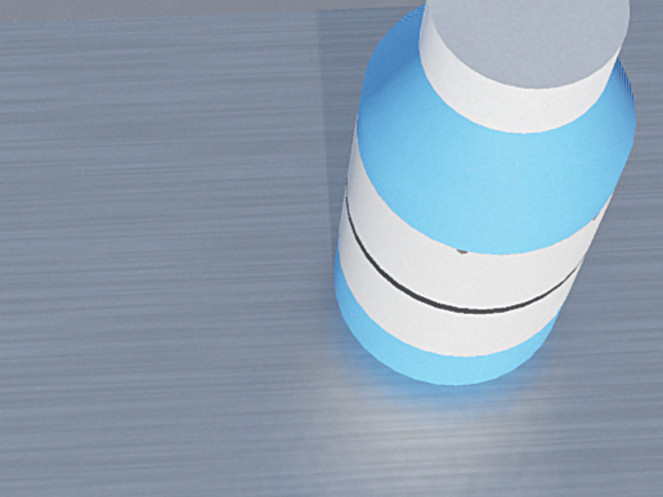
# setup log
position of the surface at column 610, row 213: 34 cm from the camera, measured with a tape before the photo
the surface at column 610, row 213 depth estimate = 34 cm.
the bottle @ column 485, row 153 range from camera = 26 cm.
